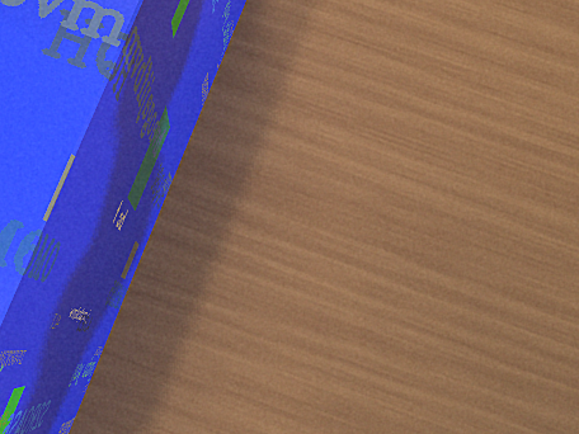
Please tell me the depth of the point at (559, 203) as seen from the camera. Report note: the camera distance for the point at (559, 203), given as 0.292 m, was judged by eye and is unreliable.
Around 0.4 m.
